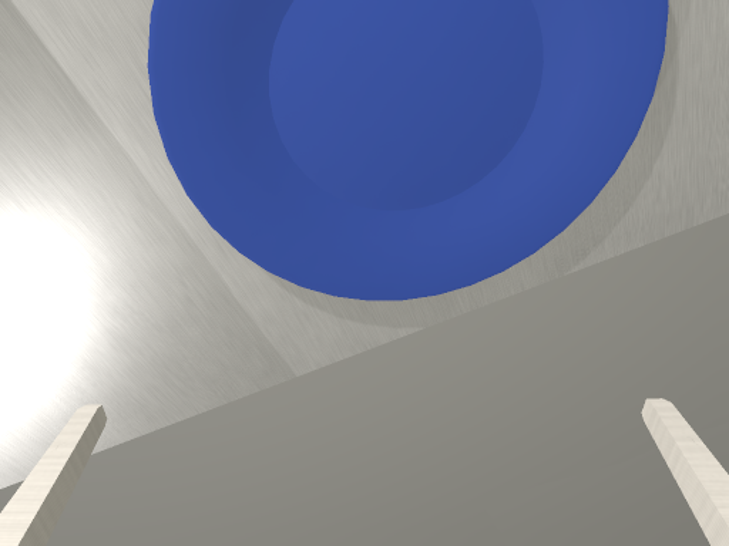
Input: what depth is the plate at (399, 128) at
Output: 295 millimetres.
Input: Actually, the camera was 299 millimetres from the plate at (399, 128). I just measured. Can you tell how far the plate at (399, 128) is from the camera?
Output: 299 millimetres.
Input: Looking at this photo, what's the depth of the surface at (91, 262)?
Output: 326 millimetres.
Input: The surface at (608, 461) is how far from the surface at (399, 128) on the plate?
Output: 2450 millimetres.
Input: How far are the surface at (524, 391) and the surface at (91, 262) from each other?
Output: 1854 millimetres.
